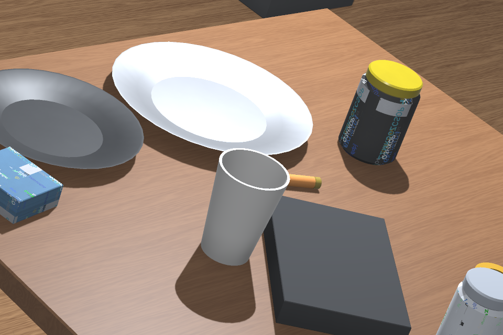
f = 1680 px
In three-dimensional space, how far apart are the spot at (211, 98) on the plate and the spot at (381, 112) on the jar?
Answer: 0.22 metres
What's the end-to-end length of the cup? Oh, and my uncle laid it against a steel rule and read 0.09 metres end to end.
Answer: 0.09 metres
